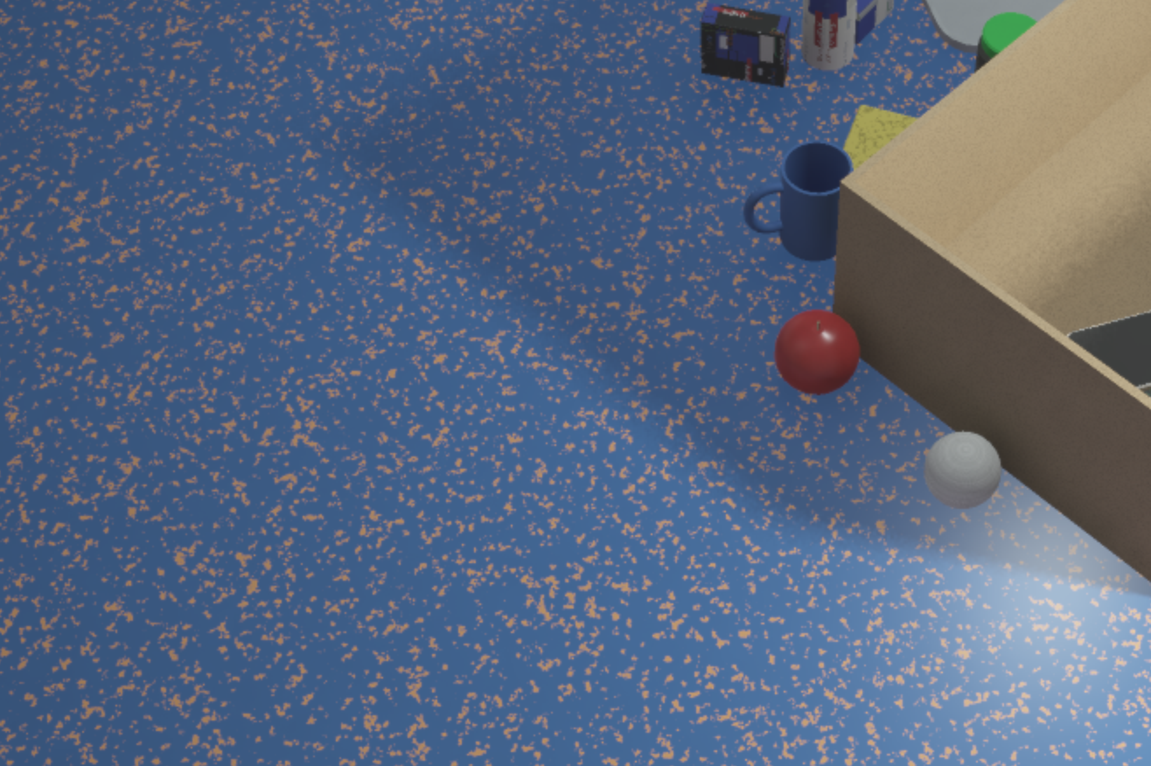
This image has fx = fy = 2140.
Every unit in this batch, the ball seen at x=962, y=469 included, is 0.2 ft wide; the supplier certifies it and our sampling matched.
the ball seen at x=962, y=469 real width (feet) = 0.2
